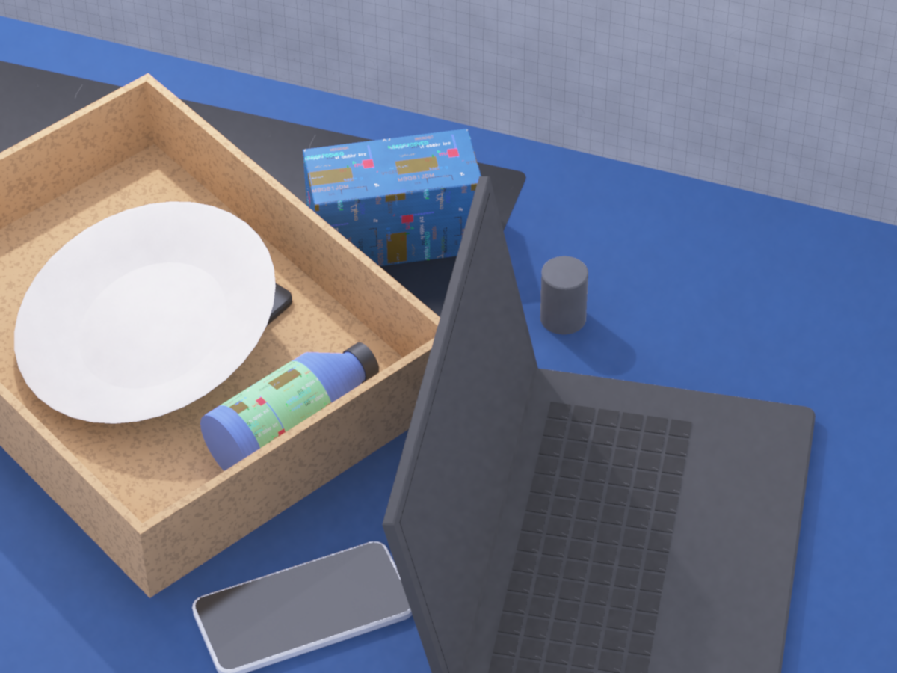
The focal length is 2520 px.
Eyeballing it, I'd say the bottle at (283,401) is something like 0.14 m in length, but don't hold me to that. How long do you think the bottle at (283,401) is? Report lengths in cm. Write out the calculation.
Depth ~ 194.1 cm
Edge pixels: (207, 447), (366, 346)
Apparent span = sqrt((366 - 207)**2 + (447 - 346)**2) = 188 px
Real span = depth * apparent span / focal length = 194.1 * 188 / 2520 = 14.5 cm
